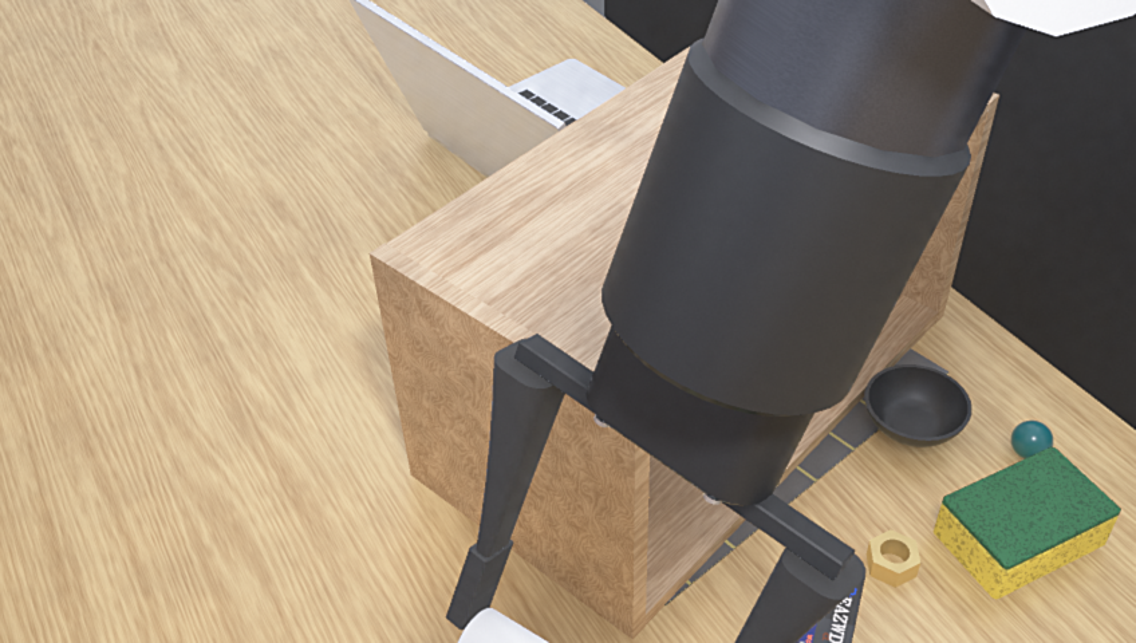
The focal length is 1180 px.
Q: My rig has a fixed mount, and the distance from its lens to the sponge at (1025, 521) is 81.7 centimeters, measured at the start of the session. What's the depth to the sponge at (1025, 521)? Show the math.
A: Depth ≈ 81.7 cm (from the question)
So the depth is 81.7 cm.
